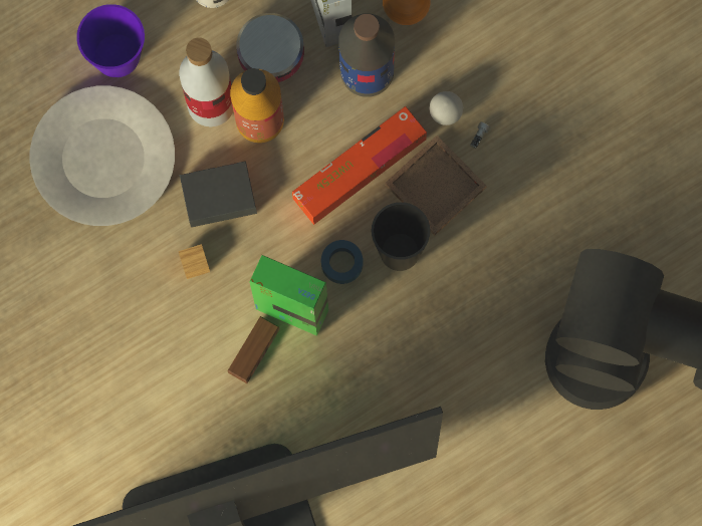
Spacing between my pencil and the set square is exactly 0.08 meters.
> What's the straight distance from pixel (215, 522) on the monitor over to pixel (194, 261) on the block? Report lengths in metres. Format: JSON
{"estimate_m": 0.44}
